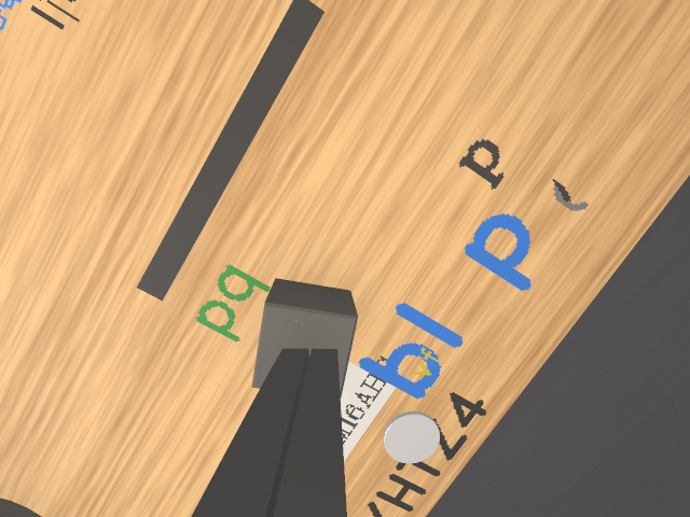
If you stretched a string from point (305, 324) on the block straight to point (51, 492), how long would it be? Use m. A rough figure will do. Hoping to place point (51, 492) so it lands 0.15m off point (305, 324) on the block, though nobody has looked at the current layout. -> 0.12
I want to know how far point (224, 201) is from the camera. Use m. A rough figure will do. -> 0.12
